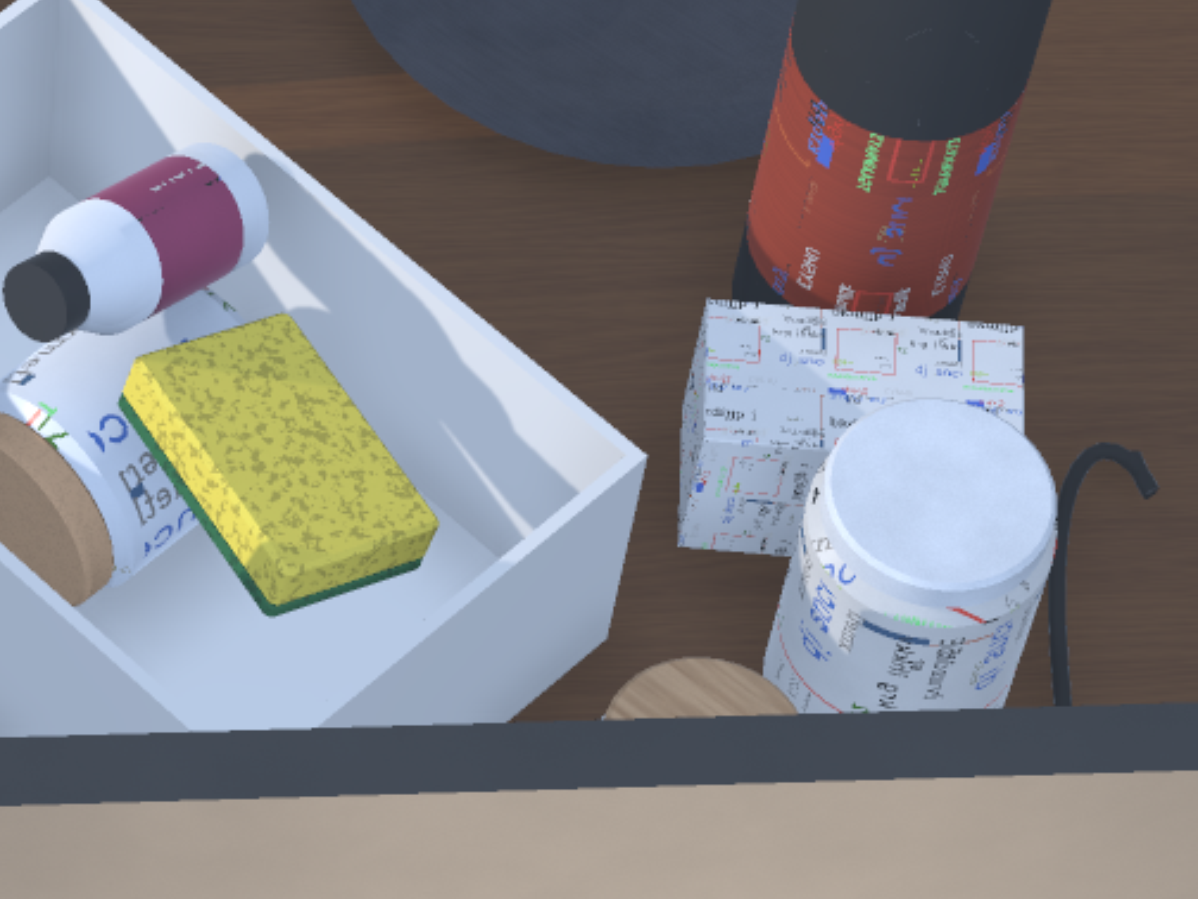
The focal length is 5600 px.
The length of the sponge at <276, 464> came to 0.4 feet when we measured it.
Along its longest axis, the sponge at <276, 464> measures 0.4 feet.
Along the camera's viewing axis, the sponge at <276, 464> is 7.2 feet out.
